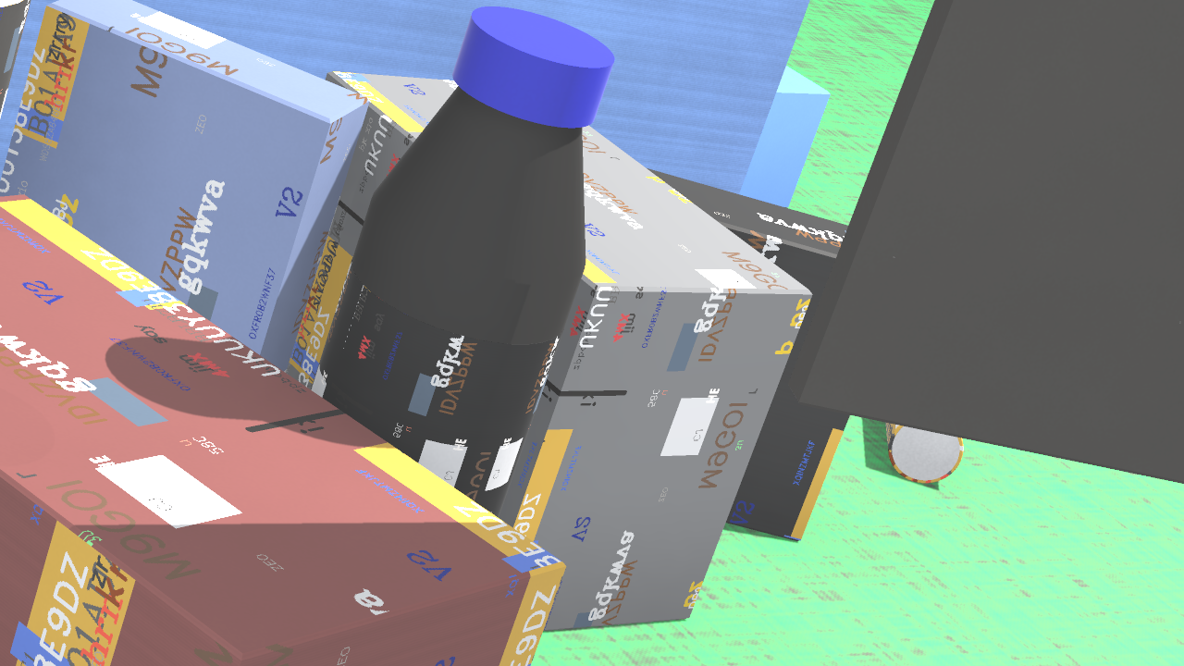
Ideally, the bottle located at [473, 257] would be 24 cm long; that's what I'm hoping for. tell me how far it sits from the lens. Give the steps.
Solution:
True size ≈ 9.3 cm
Edges: (403, 452), (550, 18)
Size in pixels = √((550 − 403)² + (452 − 18)²) = 458 px
Focal length ≈ 2860 px
Depth = focal length × true size ÷ size in pixels = 2860 × 9.3 ÷ 458 = 58.1 cm
